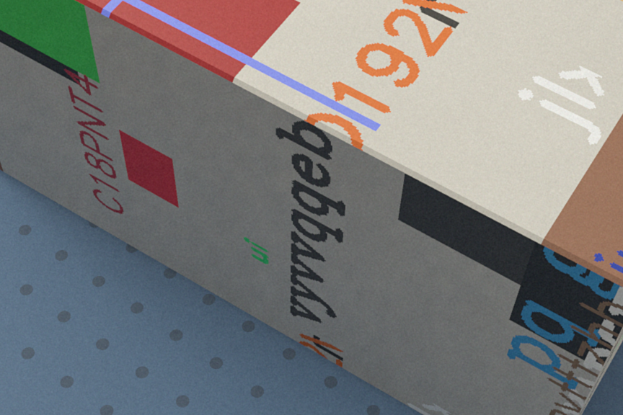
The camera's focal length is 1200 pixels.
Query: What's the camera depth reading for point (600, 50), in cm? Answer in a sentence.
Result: The camera sees point (600, 50) at a depth of 23.6 cm.
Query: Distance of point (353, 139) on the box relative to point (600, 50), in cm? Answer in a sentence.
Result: As the crow flies, point (353, 139) on the box to point (600, 50) is 5.4 cm.
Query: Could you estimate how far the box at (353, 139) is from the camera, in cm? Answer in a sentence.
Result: Along the camera's viewing axis, the box at (353, 139) is 22.2 cm out.
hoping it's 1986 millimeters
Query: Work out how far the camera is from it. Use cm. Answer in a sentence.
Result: In camera coordinates, the box at (353, 139) has a depth of 22.2 cm.
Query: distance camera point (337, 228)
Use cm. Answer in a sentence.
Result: The distance between the lens and point (337, 228) is 24.8 cm.
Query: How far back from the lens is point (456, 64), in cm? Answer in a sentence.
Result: Point (456, 64) sits 23.3 cm from the camera.
